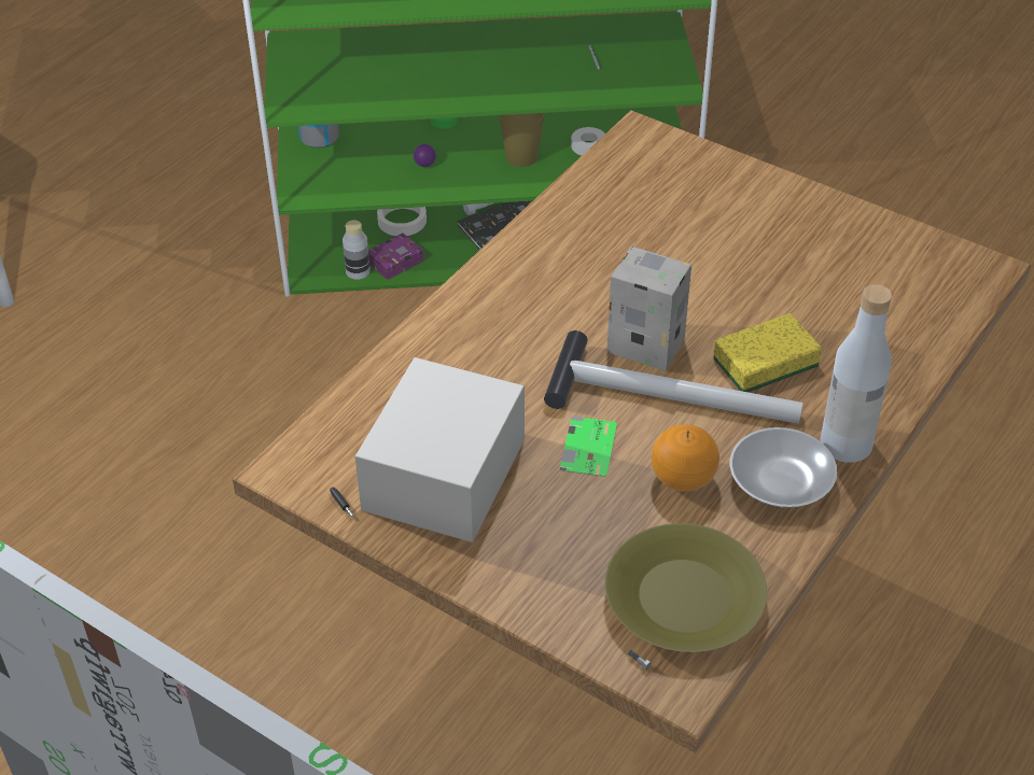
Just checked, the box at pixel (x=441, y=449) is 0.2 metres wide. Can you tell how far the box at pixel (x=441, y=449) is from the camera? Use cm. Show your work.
Actual size ≈ 20.0 cm (your figure)
Edges: (372, 428), (509, 467)
Size in the image = sqrt((509 - 372)^2 + (467 - 428)^2) = 142 px
Focal length ≈ 1610 px
Distance from the camera = focal length * actual size / size in the image = 1610 * 20.0 / 142 = 226.8 cm
